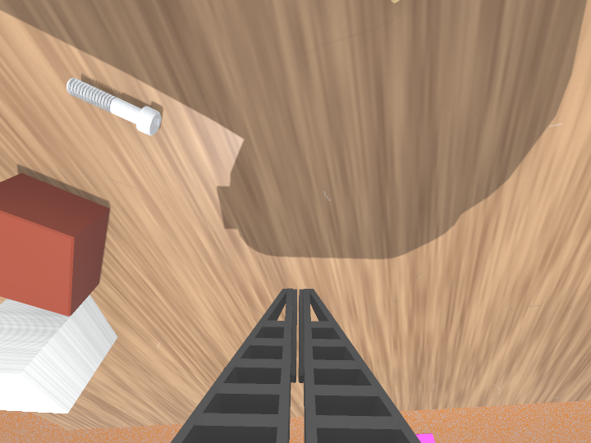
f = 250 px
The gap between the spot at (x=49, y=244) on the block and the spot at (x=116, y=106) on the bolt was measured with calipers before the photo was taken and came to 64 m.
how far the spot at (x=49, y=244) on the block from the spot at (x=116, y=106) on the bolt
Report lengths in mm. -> It looks closer to 64 mm, so I'd double-check that 64 m.
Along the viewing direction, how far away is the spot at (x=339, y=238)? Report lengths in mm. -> 125 mm.
